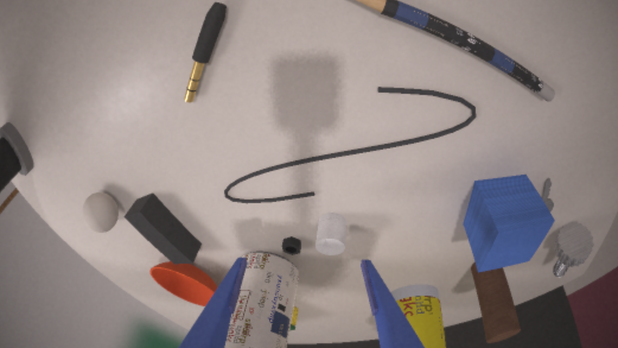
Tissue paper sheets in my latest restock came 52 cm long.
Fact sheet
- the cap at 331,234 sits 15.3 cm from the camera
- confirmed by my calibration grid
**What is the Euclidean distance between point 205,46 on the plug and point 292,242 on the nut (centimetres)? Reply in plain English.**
The distance from point 205,46 on the plug to point 292,242 on the nut is 14.1 cm.

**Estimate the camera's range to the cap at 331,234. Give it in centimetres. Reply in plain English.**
In camera coordinates, the cap at 331,234 has a depth of 15.3 cm.

